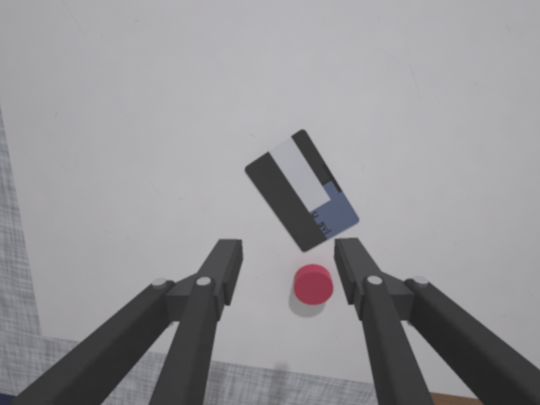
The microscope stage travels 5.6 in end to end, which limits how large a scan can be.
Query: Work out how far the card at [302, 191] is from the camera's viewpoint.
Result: It's about 8.5 in away.
